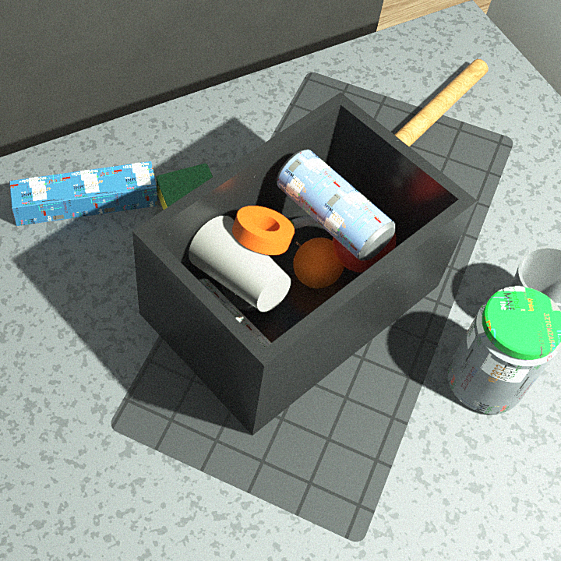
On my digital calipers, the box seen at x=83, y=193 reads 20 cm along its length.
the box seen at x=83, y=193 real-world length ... 20 cm
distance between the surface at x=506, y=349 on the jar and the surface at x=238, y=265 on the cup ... 31.3 cm
